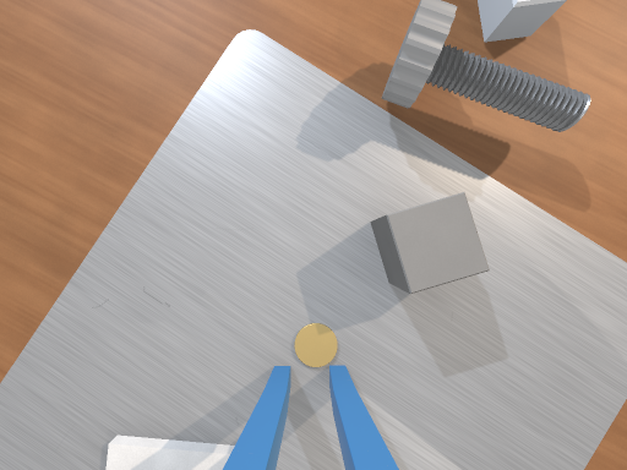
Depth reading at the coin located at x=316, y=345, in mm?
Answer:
It's roughly 163 millimeters from the lens.
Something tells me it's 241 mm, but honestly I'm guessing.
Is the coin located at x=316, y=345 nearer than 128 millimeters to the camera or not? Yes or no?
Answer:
no
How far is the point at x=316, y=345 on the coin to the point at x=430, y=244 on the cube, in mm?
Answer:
I get 89 millimeters.
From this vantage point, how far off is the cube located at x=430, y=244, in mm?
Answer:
The depth is 128 millimeters.
